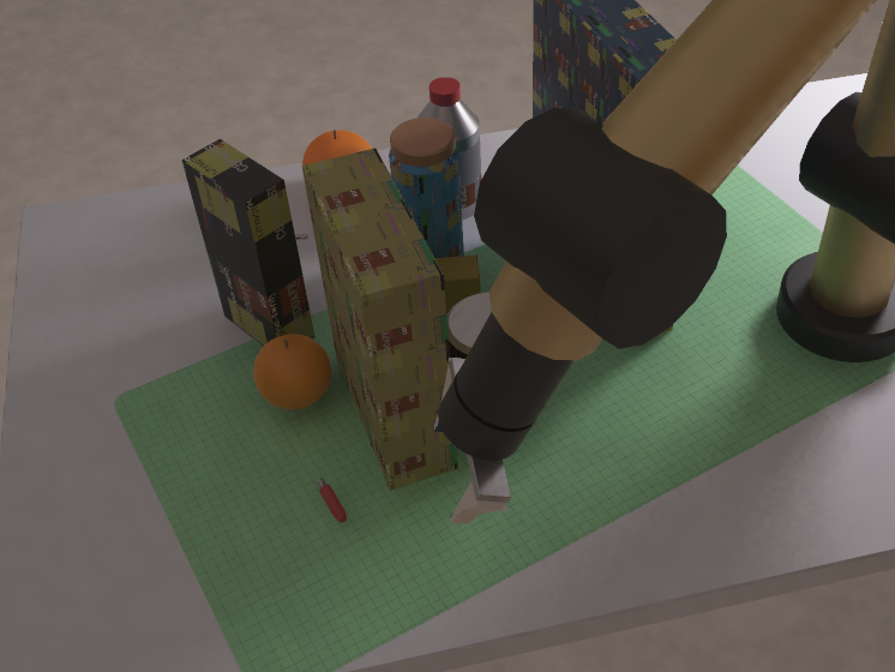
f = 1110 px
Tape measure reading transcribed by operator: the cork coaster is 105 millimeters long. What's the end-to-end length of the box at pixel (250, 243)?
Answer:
175 millimeters.
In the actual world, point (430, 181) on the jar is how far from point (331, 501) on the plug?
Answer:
298 millimeters.
